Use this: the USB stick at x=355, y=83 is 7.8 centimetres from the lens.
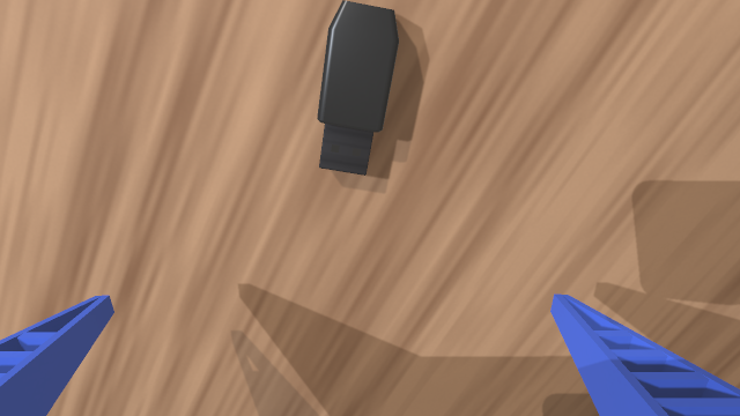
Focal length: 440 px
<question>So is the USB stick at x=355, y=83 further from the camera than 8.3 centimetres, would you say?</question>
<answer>No</answer>
